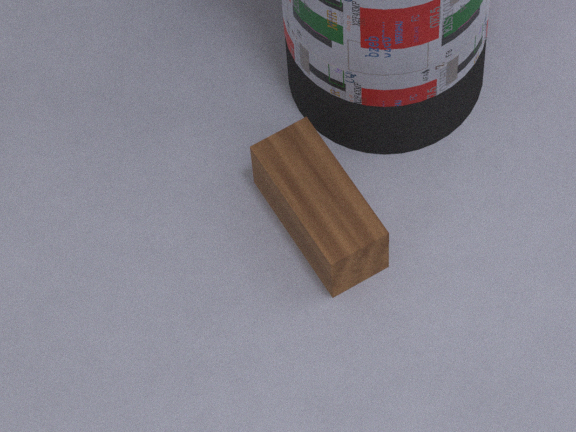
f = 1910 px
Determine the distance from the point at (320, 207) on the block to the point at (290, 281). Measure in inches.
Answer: 1.5 in
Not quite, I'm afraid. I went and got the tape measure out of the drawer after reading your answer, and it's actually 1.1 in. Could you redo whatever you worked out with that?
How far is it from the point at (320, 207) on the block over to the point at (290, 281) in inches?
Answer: 1.1 in
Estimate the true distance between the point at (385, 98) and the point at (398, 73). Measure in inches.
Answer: 0.6 in
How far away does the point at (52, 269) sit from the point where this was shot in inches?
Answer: 23.3 in
